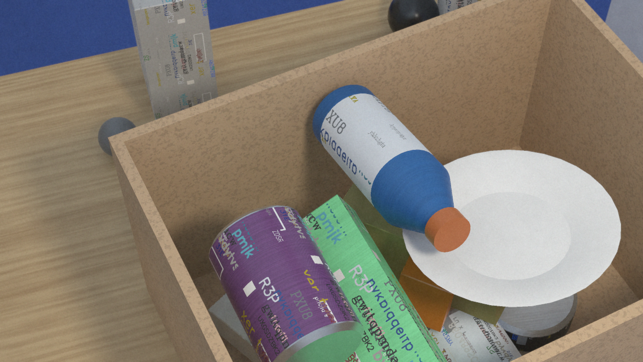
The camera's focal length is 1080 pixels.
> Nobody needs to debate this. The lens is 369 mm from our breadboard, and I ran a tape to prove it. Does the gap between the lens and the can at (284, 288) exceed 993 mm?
No
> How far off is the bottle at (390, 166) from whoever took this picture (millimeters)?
783
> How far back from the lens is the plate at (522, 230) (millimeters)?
816
